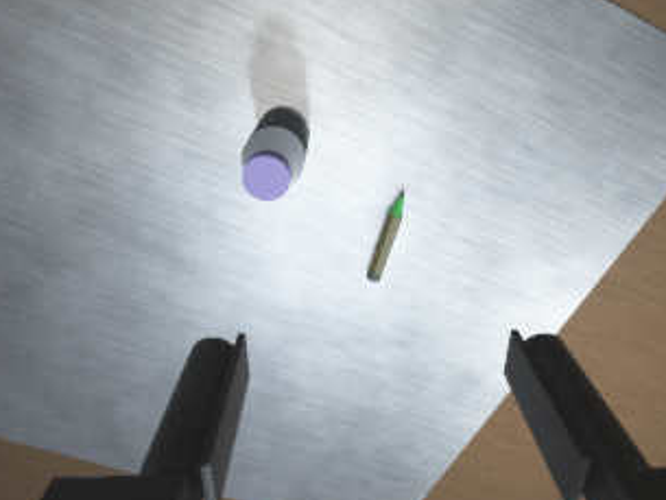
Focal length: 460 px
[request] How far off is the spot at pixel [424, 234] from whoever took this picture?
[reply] 0.433 m
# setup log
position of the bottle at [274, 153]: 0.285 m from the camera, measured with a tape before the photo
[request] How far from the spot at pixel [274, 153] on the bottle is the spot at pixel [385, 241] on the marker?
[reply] 0.168 m
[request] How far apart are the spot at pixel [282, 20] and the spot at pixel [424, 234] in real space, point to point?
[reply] 0.223 m
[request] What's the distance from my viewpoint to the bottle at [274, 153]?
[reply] 0.285 m
